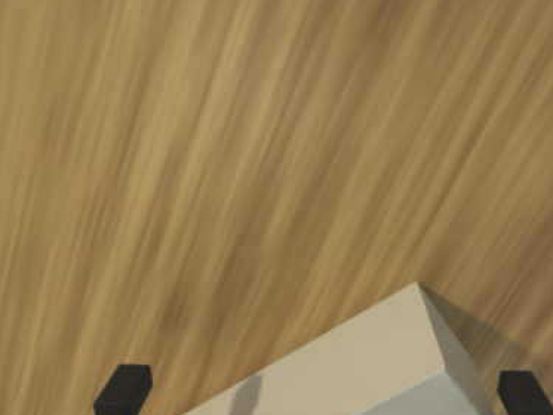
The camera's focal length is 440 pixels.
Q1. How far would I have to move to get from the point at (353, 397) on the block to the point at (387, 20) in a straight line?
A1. That's roughly 105 millimetres.

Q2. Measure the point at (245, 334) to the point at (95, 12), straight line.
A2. 113 millimetres or so.

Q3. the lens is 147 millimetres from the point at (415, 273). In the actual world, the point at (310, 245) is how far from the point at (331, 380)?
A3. It comes to 42 millimetres.

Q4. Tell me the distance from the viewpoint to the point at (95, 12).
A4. Depth: 130 millimetres.

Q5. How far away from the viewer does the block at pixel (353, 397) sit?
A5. The camera is 122 millimetres from the block at pixel (353, 397).

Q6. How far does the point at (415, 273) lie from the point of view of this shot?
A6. 147 millimetres, going by the figure you gave.

